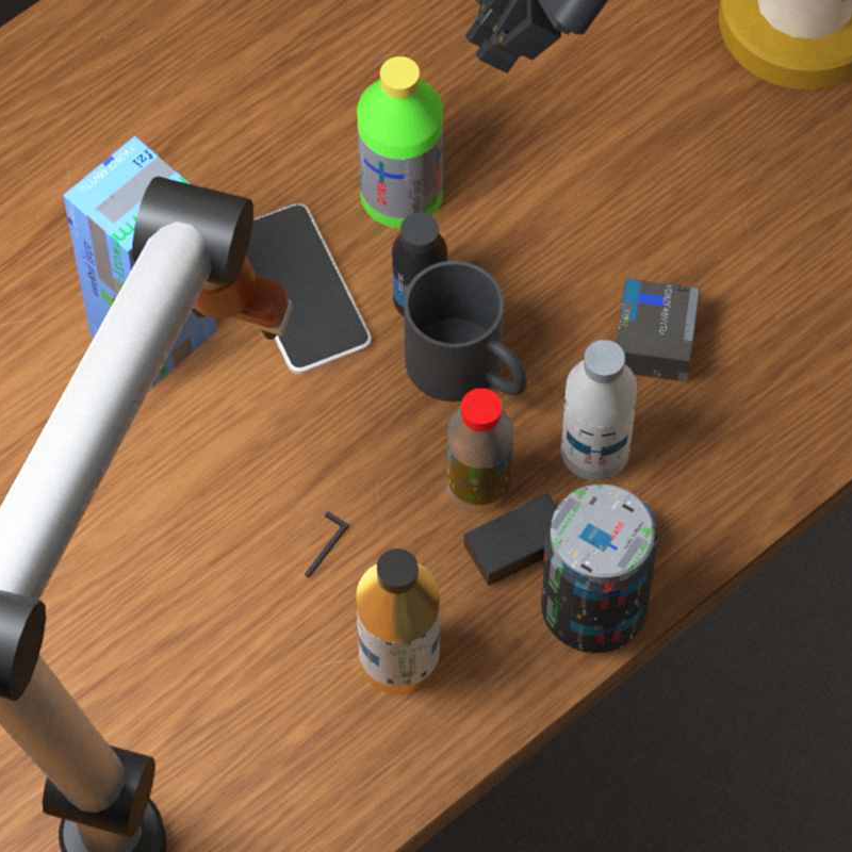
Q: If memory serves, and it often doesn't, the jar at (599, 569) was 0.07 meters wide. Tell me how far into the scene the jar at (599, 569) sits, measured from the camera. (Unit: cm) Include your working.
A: Physical size ~ 8.0 cm
Edges: (543, 564), (652, 573)
Size in pixels = sqrt((652 - 543)**2 + (573 - 564)**2) = 109 px
Focal length ~ 3150 px
Distance = focal length * physical size / size in pixels = 3150 * 8.0 / 109 = 231.2 cm
